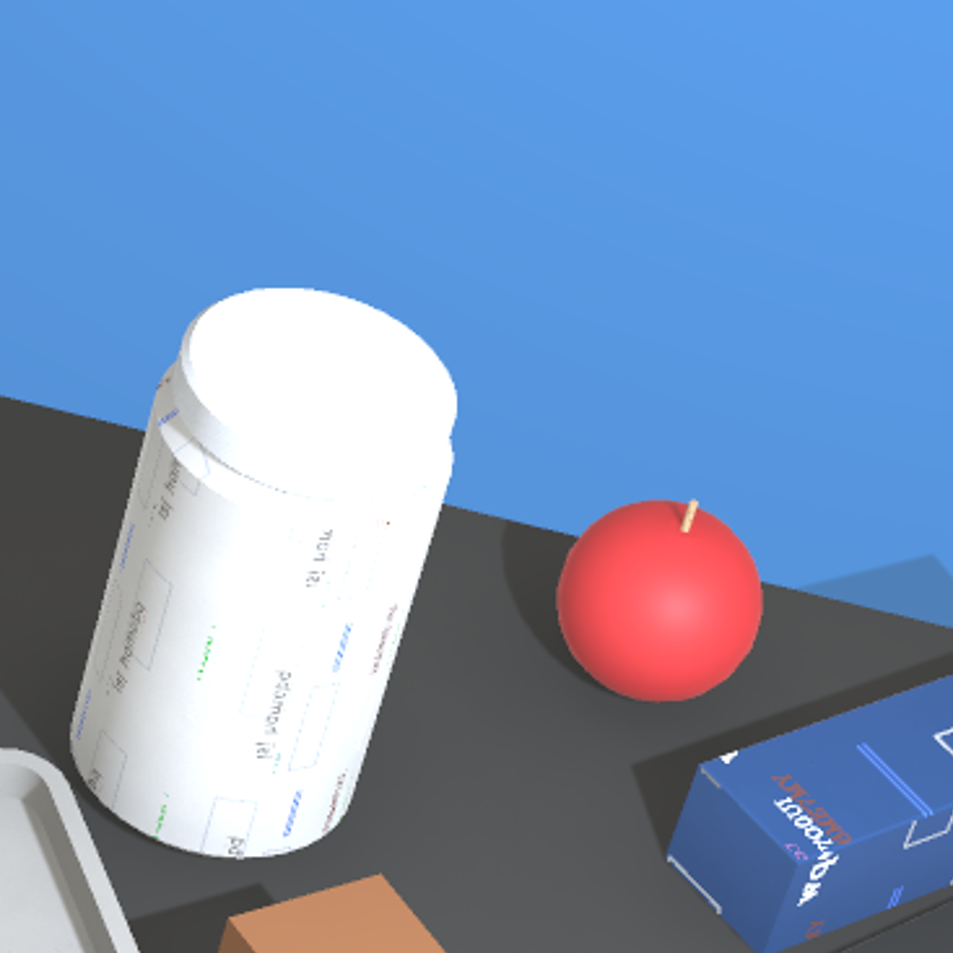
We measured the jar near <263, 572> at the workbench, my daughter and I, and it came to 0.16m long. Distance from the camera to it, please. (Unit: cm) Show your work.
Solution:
True size = 16.0 cm (your figure)
Endpoints: (185, 847), (342, 296)
Size in the image = sqrt((342 - 185)**2 + (847 - 296)**2) = 573 px
Focal length ~ 5260 px
Distance from the camera = focal length * true size / size in the image = 5260 * 16.0 / 573 = 146.9 cm
